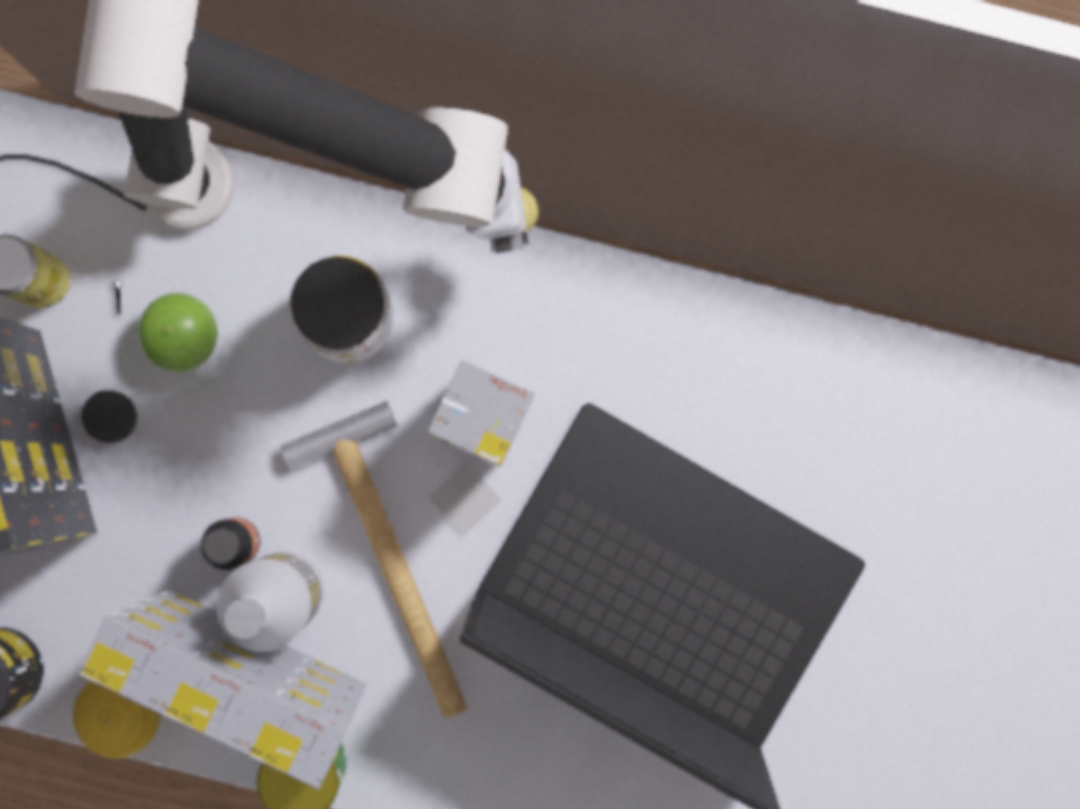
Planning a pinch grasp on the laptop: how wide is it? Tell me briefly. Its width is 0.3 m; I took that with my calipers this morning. You said it's 0.3 m.
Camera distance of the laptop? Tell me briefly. The depth is 1.5 m.
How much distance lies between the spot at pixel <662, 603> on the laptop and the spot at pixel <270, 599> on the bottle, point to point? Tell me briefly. It comes to 0.4 m.
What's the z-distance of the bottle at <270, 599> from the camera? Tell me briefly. 1.3 m from the camera.
